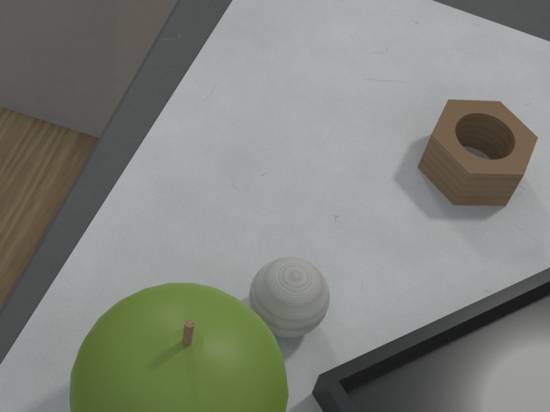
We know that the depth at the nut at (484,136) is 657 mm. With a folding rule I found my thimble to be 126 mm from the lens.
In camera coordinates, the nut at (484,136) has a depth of 657 mm.
